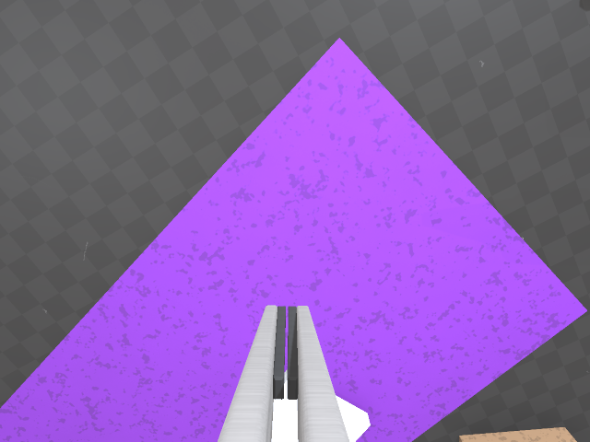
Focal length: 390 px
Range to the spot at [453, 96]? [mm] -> 191mm.
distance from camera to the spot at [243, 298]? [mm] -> 223mm.
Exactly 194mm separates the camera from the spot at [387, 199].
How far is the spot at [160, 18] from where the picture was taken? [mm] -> 169mm.
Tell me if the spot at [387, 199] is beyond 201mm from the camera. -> No.
